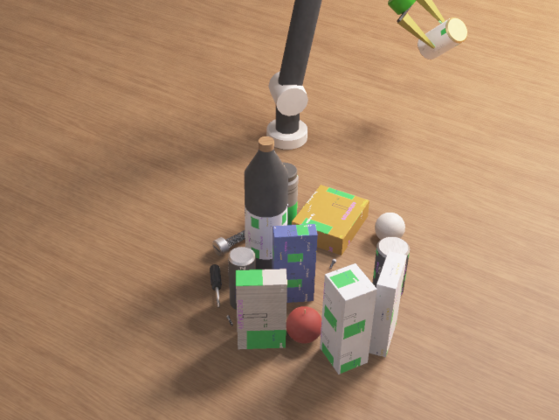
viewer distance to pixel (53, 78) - 2.33 m
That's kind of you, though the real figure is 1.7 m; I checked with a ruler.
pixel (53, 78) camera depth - 1.7 m
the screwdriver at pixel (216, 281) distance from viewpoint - 1.23 m
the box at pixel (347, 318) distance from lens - 1.04 m
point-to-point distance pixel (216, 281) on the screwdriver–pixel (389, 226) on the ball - 0.29 m
